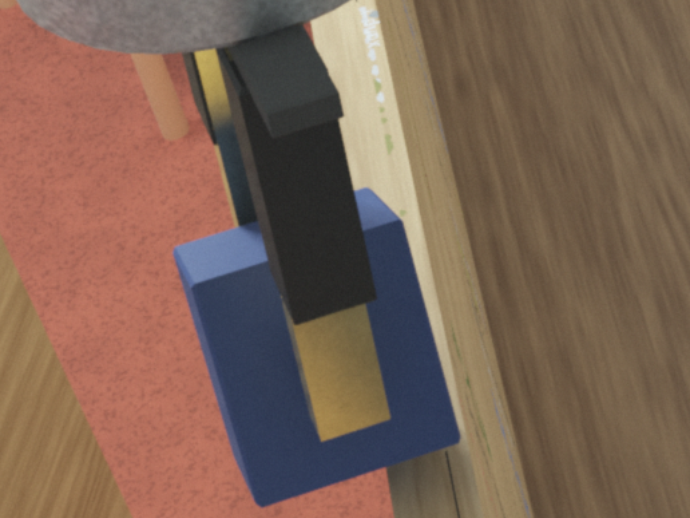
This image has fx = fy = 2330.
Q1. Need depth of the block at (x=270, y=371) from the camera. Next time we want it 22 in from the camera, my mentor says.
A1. I'd estimate 20 in.

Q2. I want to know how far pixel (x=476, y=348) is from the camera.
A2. It's 29.1 in away.

